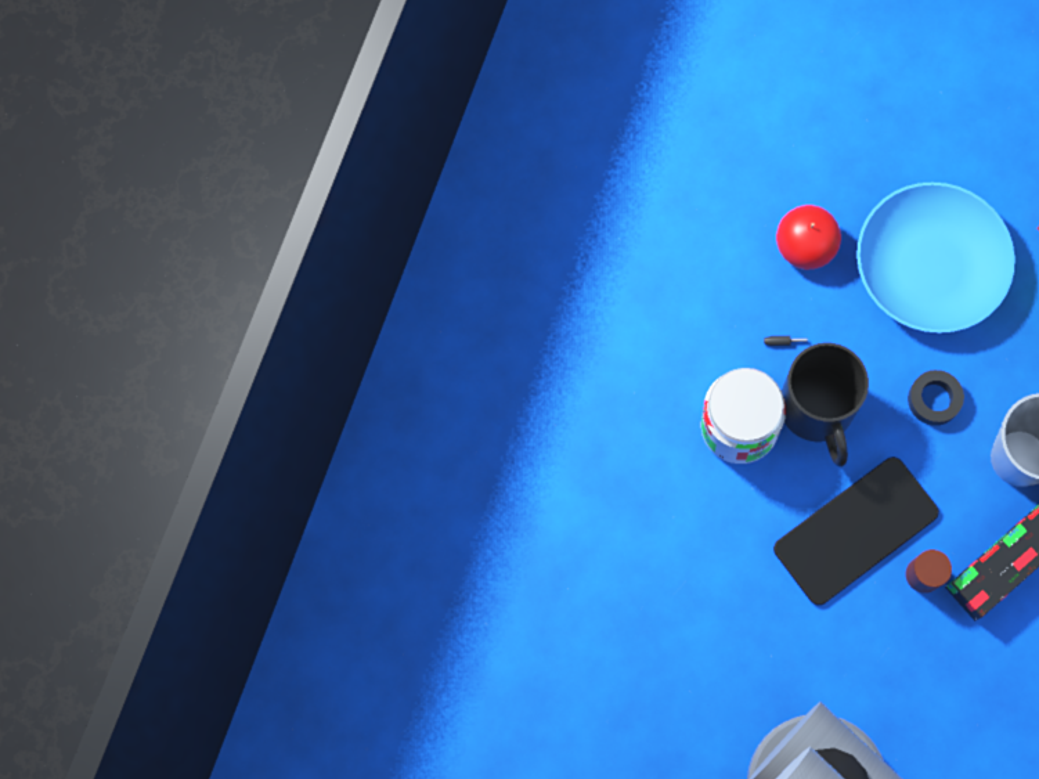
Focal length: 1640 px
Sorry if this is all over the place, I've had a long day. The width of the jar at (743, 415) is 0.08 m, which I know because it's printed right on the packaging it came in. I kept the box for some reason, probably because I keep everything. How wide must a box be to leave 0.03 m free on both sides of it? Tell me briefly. It works out to 0.14 m.
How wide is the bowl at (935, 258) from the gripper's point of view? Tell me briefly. The true width of the bowl at (935, 258) is 0.16 m.
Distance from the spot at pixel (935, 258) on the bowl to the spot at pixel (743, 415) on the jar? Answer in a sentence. The vector from the spot at pixel (743, 415) on the jar to the spot at pixel (935, 258) on the bowl has a length of 0.31 m.
